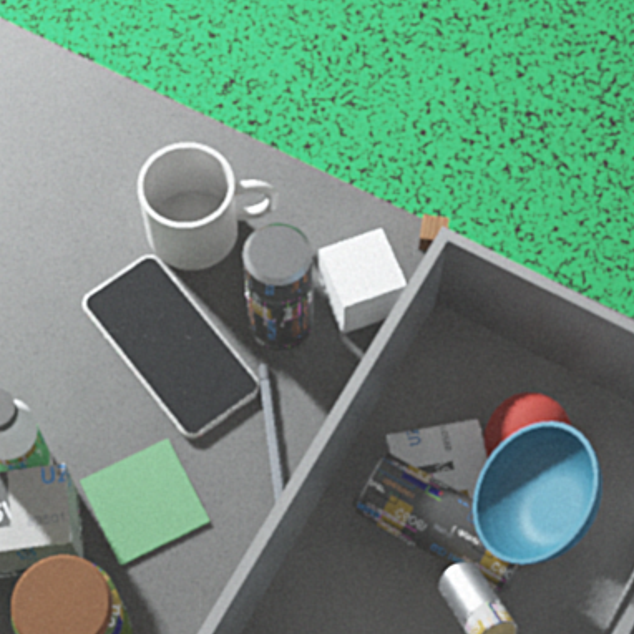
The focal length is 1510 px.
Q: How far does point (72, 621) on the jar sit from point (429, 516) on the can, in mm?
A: 272
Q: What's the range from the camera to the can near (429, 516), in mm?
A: 1123
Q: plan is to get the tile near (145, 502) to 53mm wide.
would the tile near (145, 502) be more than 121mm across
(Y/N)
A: N
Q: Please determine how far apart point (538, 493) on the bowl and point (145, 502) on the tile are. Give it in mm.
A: 313
